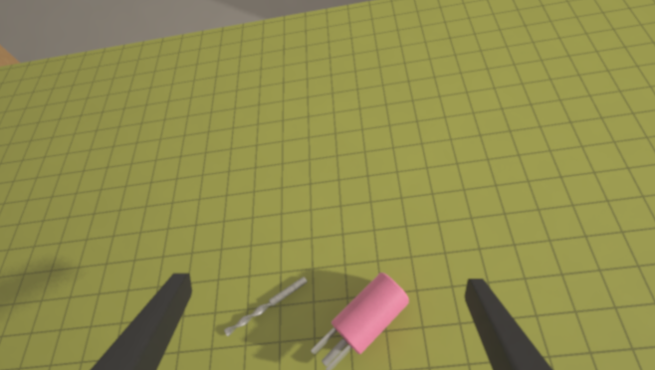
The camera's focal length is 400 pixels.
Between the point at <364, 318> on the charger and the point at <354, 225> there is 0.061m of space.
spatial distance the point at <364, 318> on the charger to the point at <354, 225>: 0.061m.
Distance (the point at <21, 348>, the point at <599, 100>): 0.374m.
